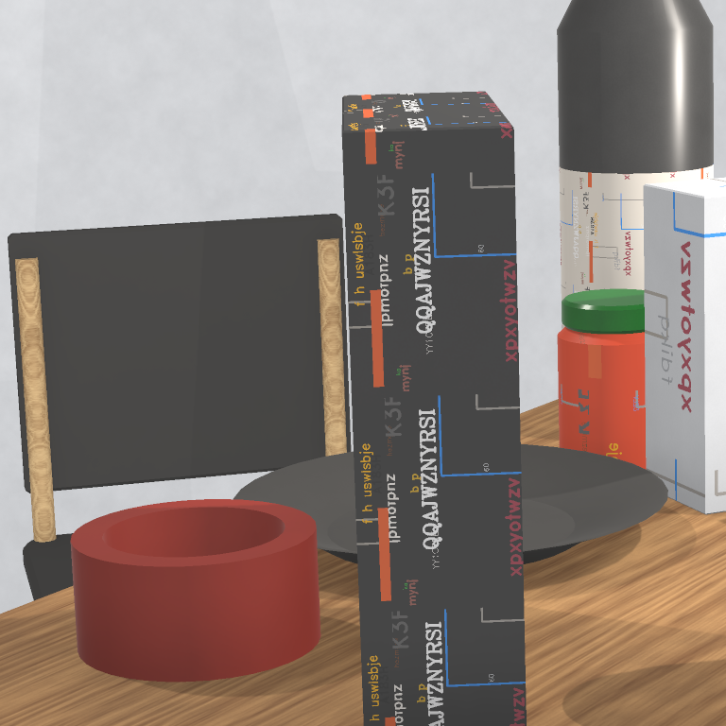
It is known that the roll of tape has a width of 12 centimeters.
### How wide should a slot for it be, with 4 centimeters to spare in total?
16 centimeters.

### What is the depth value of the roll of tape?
105.9 centimeters.

